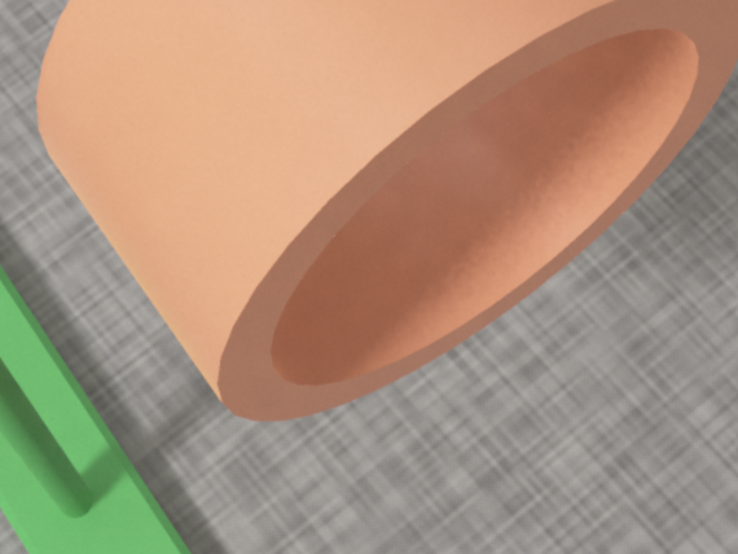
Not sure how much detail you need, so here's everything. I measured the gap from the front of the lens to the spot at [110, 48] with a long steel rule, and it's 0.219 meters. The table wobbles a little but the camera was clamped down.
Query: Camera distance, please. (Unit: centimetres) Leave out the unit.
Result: 21.9
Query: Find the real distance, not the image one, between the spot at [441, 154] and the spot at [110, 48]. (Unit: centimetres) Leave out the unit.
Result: 8.2
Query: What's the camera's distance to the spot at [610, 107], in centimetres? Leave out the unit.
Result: 26.9
